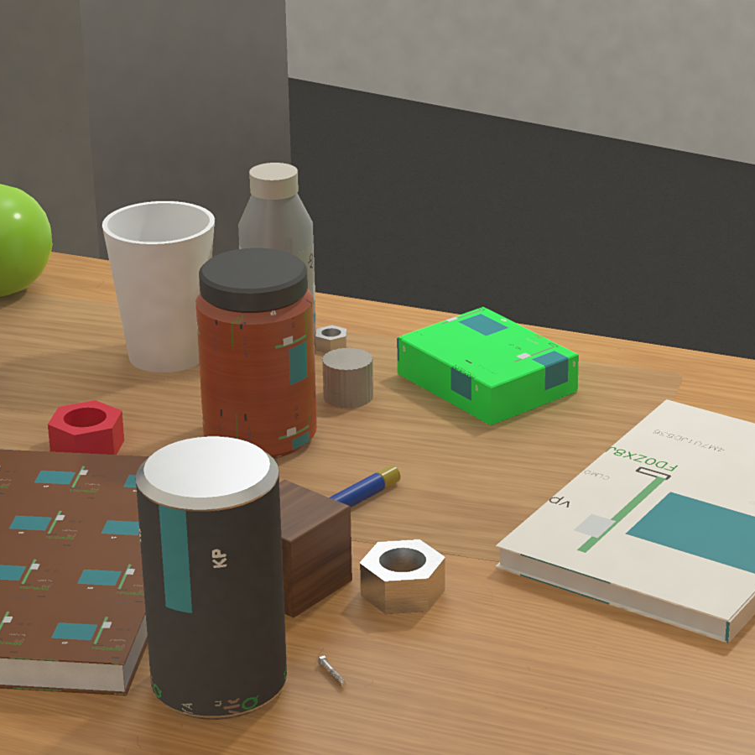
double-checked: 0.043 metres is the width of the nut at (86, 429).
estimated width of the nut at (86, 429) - 0.043 metres
